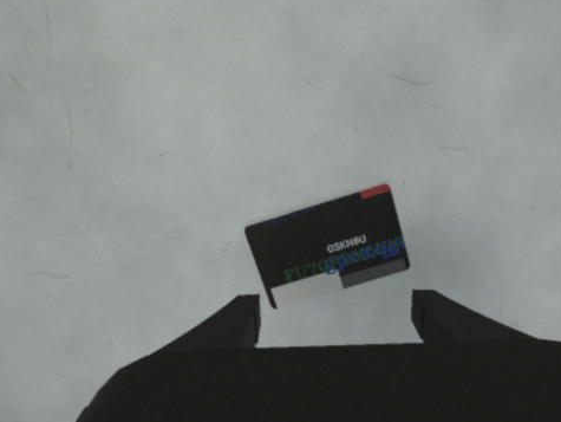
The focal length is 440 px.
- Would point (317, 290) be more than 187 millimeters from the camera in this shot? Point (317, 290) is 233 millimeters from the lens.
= Yes.
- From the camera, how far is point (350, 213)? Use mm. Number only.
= 222
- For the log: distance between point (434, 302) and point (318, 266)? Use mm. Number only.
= 99
